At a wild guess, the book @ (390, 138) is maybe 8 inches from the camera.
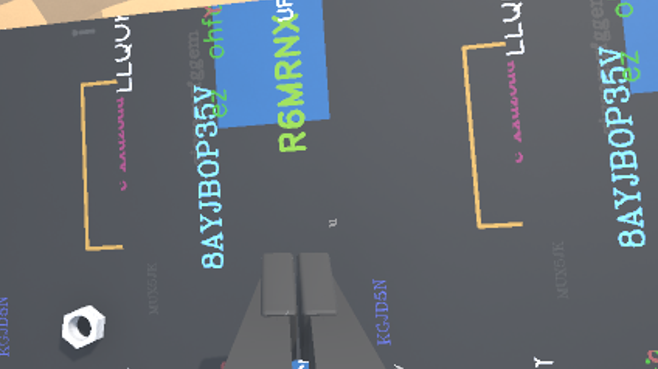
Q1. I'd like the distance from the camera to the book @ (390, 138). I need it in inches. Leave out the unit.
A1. 6

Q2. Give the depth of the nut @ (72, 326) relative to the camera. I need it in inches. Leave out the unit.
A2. 6

